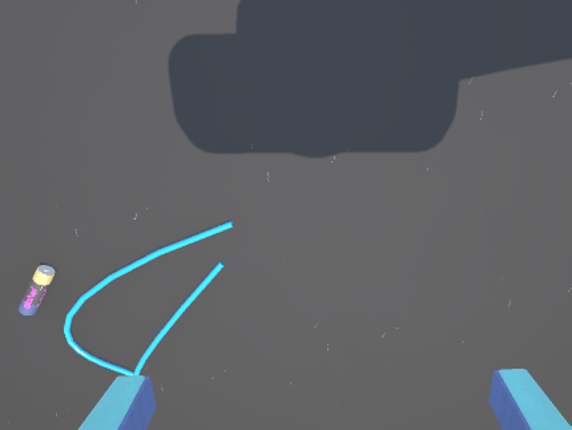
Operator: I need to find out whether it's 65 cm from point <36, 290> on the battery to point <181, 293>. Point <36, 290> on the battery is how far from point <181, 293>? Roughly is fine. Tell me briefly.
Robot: It's about 12 cm.
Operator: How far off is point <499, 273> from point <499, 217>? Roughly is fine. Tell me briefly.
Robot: Estimated: 5 cm.
